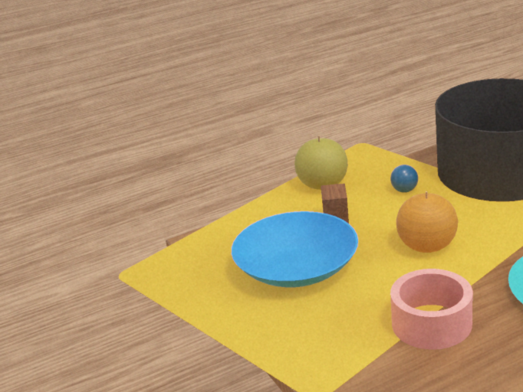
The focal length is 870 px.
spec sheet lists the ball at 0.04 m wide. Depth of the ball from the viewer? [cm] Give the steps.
True span ≈ 4.0 cm (your figure)
Opposite edges: (390, 178), (418, 178)
Span in the image = 418 - 390 = 28 px
Depth = focal length × true span / span in the image = 870 × 4.0 / 28 = 124.3 cm
